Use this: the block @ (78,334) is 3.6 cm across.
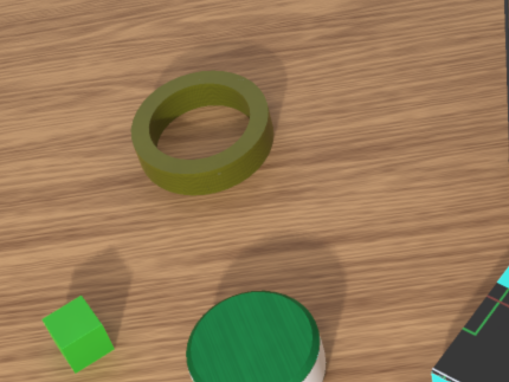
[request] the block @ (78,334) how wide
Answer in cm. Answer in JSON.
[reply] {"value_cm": 3.6}
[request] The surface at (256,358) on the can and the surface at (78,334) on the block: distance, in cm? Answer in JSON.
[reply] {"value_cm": 14.7}
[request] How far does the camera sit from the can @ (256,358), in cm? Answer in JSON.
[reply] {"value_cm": 91}
